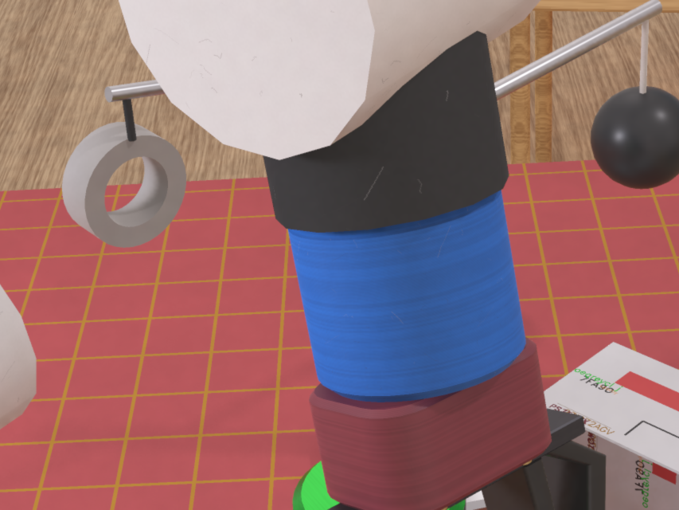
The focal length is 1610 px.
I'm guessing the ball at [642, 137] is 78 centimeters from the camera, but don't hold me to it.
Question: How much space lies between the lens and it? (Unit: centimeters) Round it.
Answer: 87

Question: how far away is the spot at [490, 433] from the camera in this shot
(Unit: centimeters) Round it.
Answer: 45

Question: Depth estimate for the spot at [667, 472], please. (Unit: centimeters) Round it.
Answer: 74

